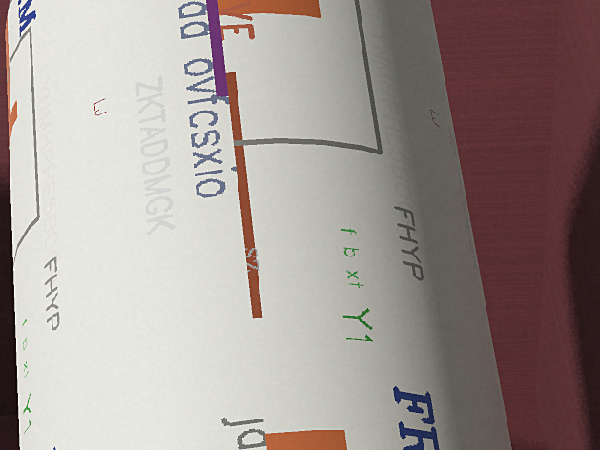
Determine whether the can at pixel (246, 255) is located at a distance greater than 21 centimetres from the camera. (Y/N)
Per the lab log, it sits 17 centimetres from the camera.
N.
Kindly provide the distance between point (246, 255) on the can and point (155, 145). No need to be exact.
I get 2 centimetres.
